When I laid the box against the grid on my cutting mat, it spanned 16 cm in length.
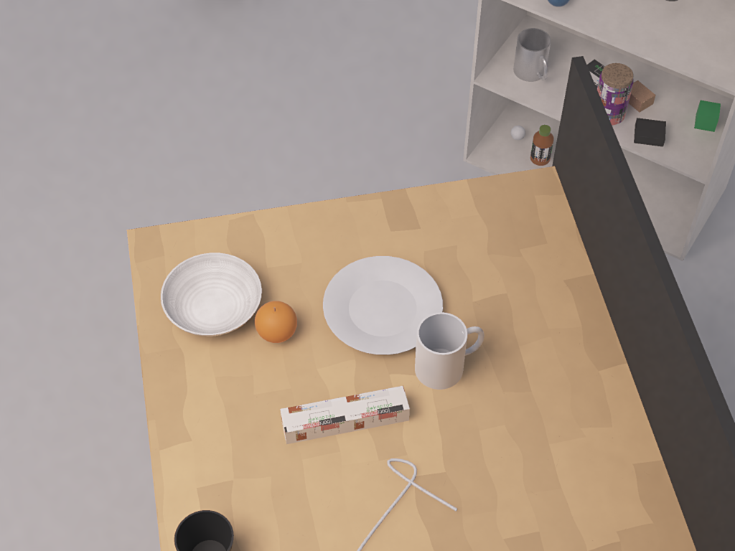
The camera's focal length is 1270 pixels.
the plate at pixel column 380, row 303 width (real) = 14 cm.
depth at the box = 161 cm.
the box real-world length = 16 cm.
